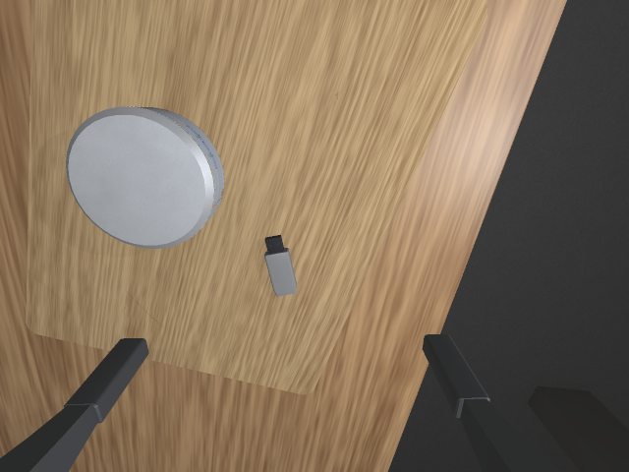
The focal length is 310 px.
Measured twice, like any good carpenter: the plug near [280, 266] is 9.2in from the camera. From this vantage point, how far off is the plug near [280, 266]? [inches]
The z-distance from the camera to the plug near [280, 266] is 9.2in.
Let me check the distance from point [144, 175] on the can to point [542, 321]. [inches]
In the real scene, point [144, 175] on the can and point [542, 321] are separated by 66.8in, point to point.
